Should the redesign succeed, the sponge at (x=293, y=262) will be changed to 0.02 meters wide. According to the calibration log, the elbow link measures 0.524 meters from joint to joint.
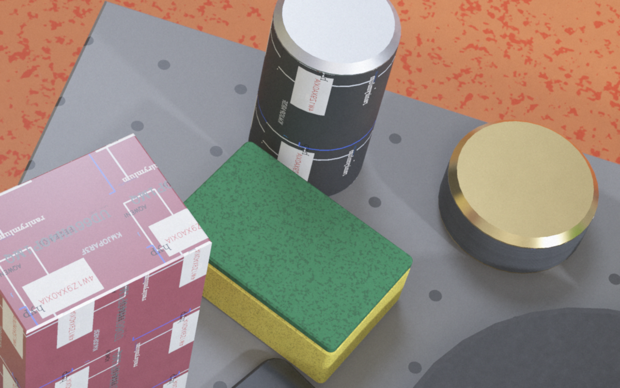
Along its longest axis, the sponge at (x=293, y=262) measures 0.118 meters.
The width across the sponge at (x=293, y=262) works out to 0.081 meters.
